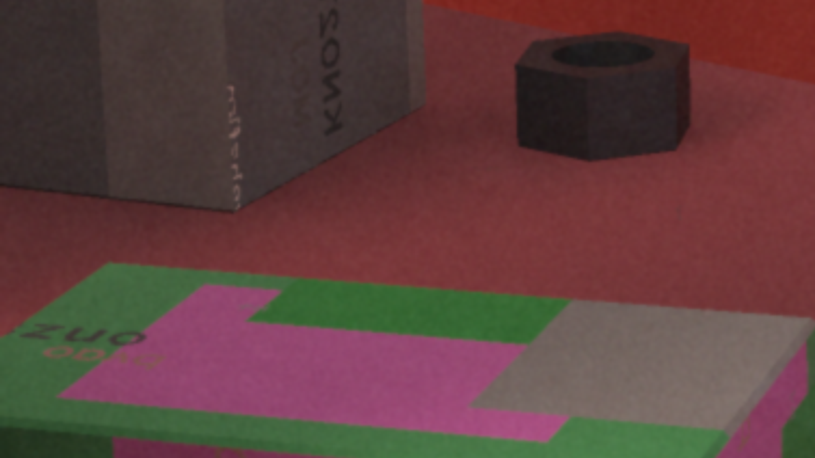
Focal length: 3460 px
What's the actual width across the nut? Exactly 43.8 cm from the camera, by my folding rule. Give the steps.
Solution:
Distance: about 43.8 cm, as given
Opposite edges: (518, 99), (688, 93)
Span in the image = sqrt((688 - 518)^2 + (99 - 93)^2) = 170 px
Real span = distance * span in the image / focal length = 43.8 * 170 / 3460 = 2.2 cm
